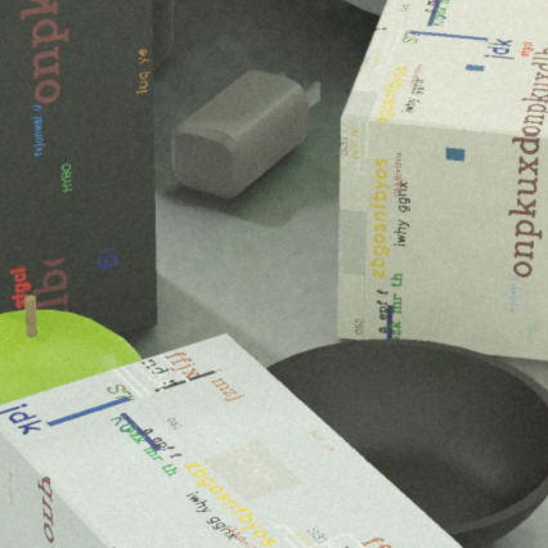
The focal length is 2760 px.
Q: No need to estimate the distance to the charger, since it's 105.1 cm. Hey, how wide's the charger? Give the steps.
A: Depth = 105.1 cm (as stated)
Opposite edges: (219, 93), (274, 163)
Size in pixels = sqrt((274 - 219)^2 + (163 - 93)^2) = 89 px
Actual size = depth * size in pixels / focal length = 105.1 * 89 / 2760 = 3.4 cm
